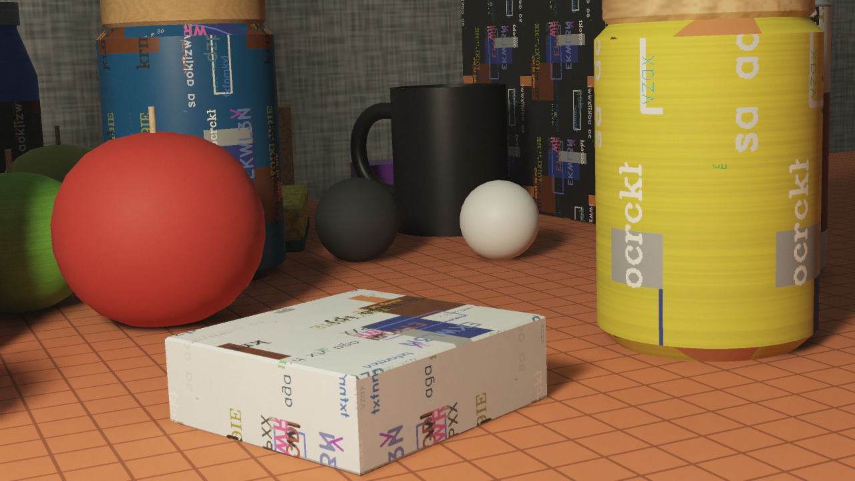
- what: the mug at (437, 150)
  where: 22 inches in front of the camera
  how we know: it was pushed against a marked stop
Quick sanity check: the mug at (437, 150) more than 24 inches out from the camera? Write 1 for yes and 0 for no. 0
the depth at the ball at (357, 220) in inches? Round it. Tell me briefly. That's 19 inches.
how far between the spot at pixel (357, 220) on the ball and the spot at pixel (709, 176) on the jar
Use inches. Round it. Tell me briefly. It comes to 8 inches.
